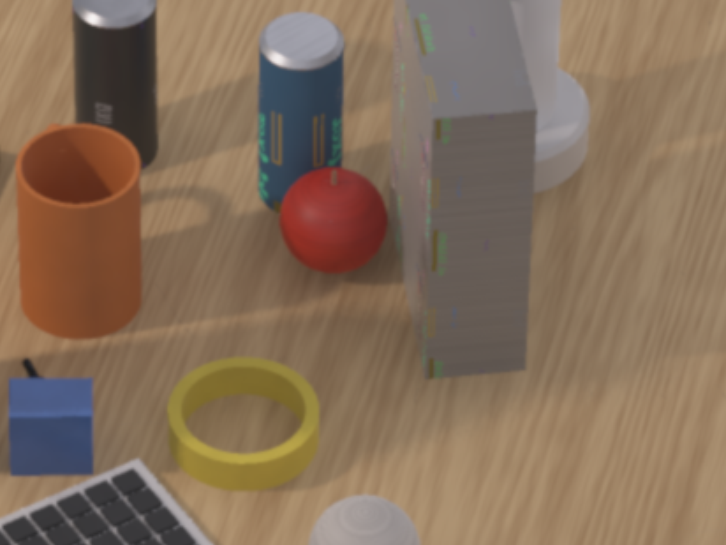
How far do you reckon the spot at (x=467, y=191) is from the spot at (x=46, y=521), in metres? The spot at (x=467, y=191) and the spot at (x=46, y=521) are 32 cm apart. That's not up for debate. 0.32 m
